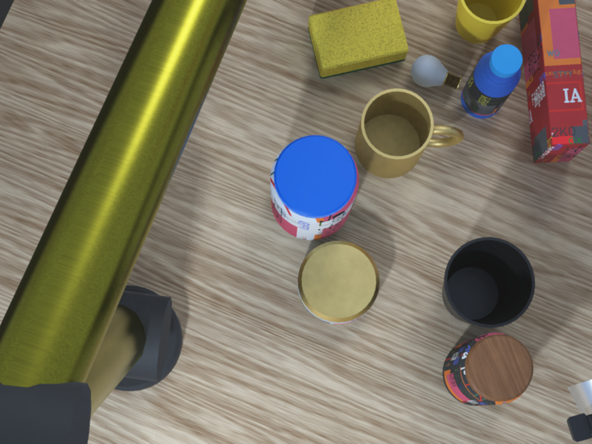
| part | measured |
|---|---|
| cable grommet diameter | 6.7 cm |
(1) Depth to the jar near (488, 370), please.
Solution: 110.8 cm
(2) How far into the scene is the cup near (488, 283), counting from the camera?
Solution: 126.9 cm
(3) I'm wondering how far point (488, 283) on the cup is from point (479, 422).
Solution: 14.5 cm
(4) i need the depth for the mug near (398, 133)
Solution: 129.3 cm
